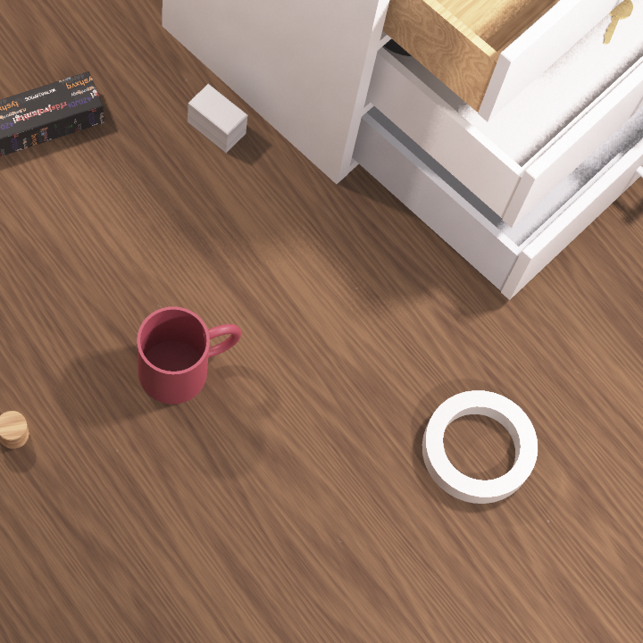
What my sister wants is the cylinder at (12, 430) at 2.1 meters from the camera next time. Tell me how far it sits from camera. The camera is 1.6 meters from the cylinder at (12, 430).
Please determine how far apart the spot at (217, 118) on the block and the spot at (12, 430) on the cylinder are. 0.4 meters or so.
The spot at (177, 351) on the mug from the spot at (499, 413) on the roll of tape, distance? Estimated: 0.3 meters.
